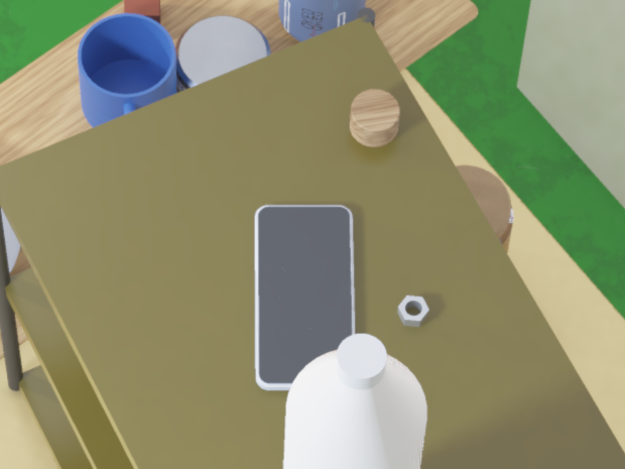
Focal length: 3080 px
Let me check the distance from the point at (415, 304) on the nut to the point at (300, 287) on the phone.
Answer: About 0.08 meters.
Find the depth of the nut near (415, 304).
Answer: The camera is 2.21 meters from the nut near (415, 304).
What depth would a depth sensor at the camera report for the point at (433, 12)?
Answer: About 2.76 meters from the camera.
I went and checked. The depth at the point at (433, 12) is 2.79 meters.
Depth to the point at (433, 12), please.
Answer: No need to estimate: it's 2.79 meters.
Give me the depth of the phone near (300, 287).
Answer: The depth is 2.23 meters.
